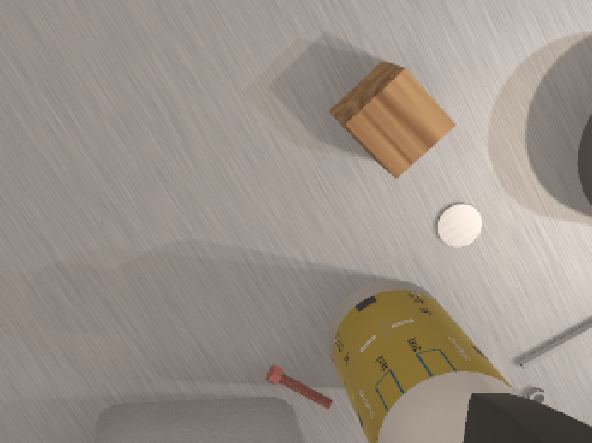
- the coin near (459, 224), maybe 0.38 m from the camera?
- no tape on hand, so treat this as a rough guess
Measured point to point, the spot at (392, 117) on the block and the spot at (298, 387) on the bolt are 0.167 m apart.
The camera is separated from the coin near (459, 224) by 0.432 m.
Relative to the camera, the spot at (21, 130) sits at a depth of 0.378 m.
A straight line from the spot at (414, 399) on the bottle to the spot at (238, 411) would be 0.133 m long.
